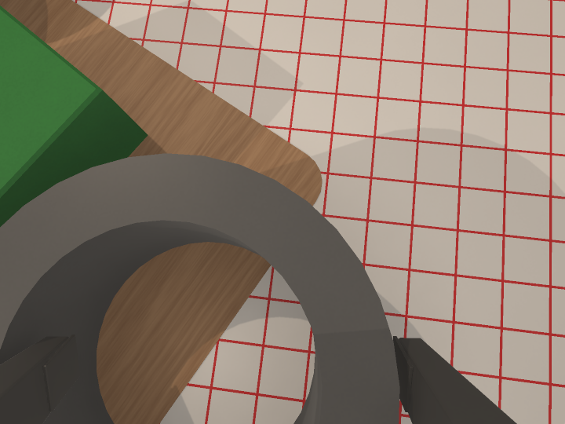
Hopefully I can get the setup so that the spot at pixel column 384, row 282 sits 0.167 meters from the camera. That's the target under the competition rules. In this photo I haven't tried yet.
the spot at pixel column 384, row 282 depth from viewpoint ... 0.14 meters
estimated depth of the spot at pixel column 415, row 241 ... 0.142 meters
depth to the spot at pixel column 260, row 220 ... 0.097 meters
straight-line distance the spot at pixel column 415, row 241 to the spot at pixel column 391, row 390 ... 0.065 meters
